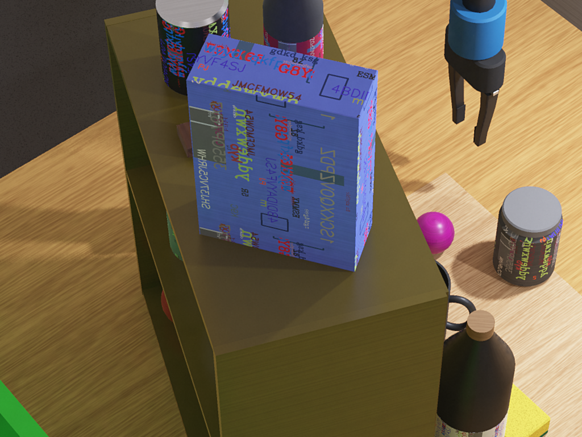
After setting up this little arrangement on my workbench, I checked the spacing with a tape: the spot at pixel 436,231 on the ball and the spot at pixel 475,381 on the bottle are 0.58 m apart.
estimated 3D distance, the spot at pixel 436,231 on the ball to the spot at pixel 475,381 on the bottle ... 0.58 m.
